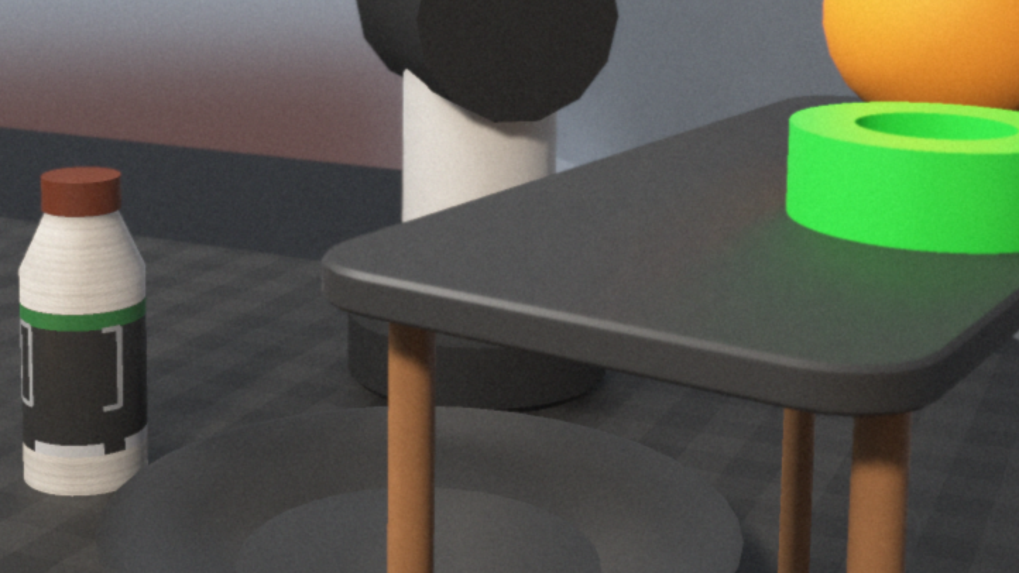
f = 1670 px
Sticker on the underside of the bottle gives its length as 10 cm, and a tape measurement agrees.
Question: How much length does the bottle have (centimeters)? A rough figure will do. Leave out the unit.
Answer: 10

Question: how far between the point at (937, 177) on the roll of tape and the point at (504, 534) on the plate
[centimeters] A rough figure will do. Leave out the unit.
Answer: 26

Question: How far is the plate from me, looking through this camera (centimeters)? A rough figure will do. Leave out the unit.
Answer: 48

